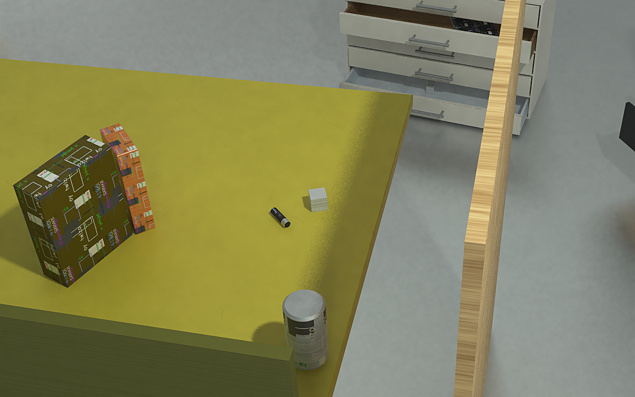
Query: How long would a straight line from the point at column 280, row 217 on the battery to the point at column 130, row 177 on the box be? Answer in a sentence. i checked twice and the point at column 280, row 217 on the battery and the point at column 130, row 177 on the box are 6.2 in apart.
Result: The straight-line distance between the point at column 280, row 217 on the battery and the point at column 130, row 177 on the box is 6.2 in.
